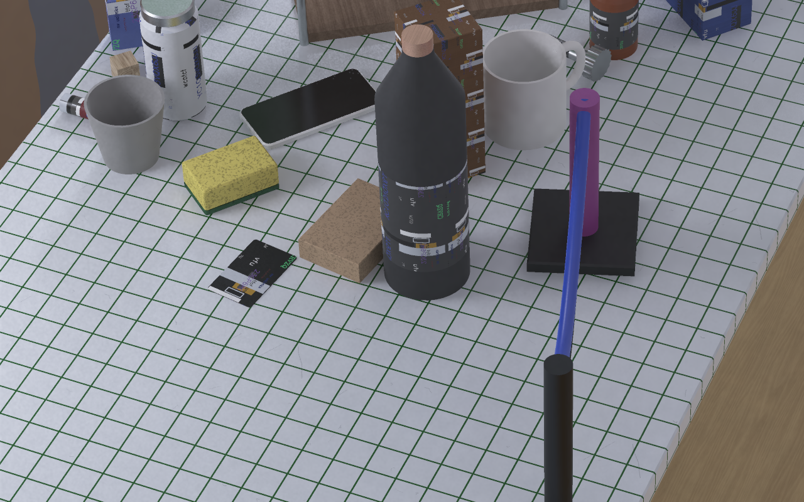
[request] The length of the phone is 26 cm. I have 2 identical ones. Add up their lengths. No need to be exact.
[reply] 52 cm
